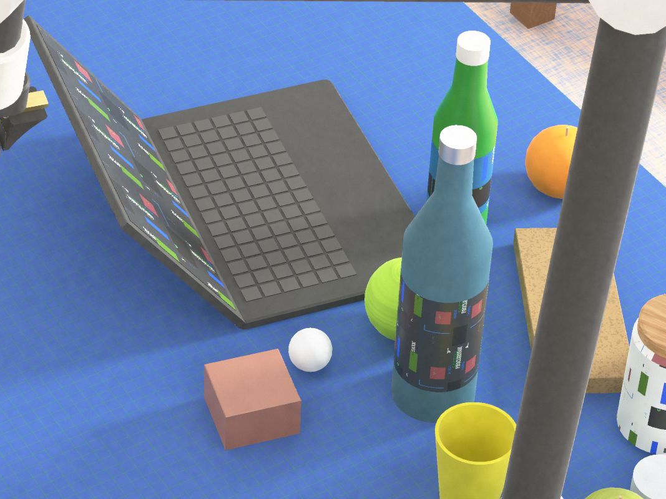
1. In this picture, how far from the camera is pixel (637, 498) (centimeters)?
181 cm
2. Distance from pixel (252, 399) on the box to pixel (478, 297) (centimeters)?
22 cm
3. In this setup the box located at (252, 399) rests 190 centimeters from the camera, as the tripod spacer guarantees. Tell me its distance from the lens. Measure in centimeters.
190 cm
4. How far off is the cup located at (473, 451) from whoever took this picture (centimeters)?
187 cm
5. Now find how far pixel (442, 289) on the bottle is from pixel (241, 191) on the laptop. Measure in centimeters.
37 cm
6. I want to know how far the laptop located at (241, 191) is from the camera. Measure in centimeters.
215 cm
